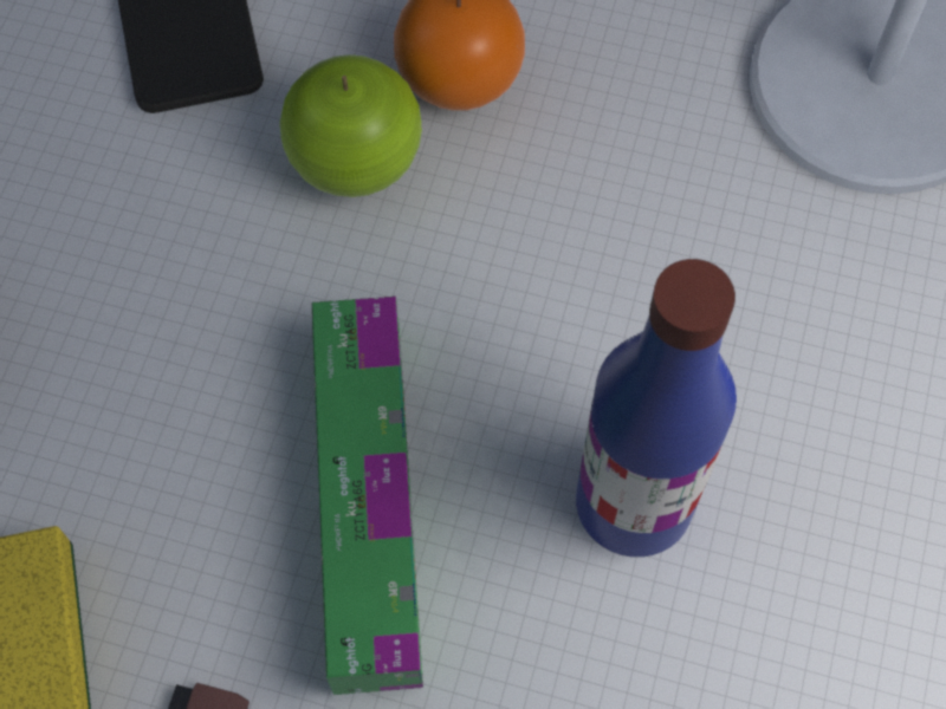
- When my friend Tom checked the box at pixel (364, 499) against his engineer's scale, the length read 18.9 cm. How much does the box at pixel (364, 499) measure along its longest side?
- The span of the box at pixel (364, 499) along its longest direction is 18.9 cm.
